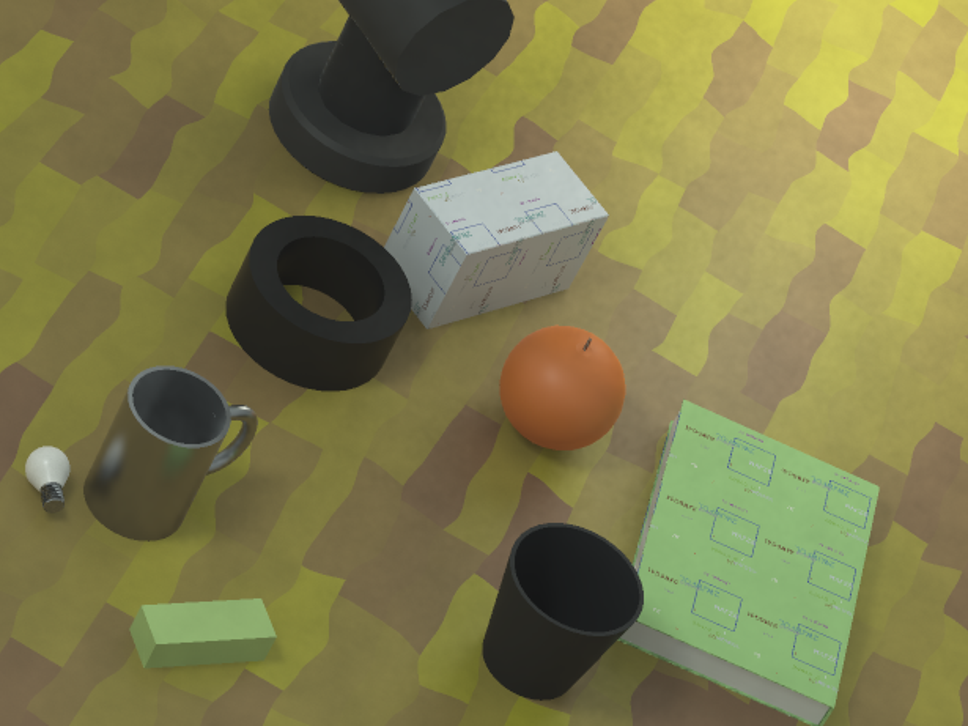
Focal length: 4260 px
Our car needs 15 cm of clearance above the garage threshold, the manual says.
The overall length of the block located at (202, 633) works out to 9 cm.
